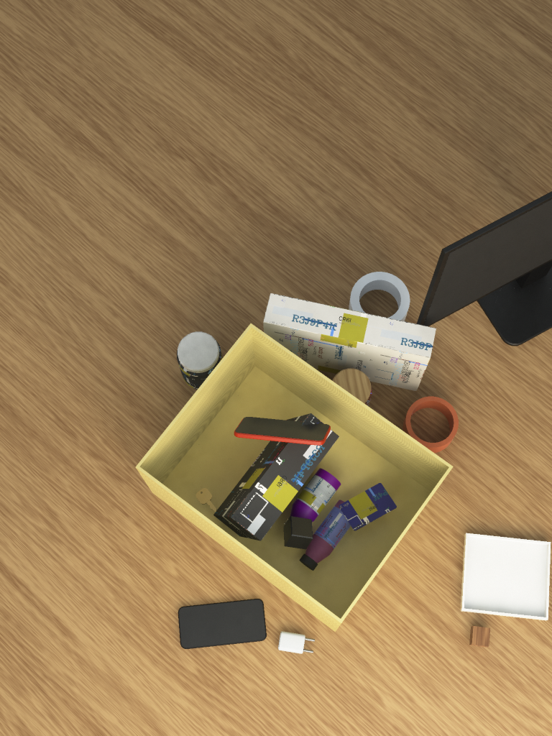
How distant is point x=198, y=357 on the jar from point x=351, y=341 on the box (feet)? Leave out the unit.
0.9

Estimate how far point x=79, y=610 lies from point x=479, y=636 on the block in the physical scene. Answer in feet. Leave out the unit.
2.2

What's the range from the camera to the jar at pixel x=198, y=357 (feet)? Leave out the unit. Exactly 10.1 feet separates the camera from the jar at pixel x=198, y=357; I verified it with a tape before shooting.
10.1

